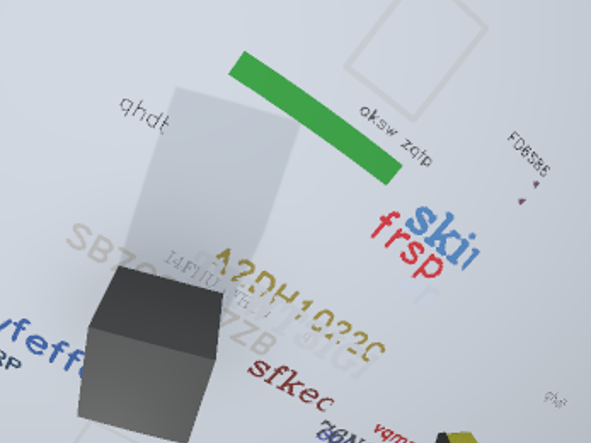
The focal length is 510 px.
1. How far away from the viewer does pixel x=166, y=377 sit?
13.1 cm
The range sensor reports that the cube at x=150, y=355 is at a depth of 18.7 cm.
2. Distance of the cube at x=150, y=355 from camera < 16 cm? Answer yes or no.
no
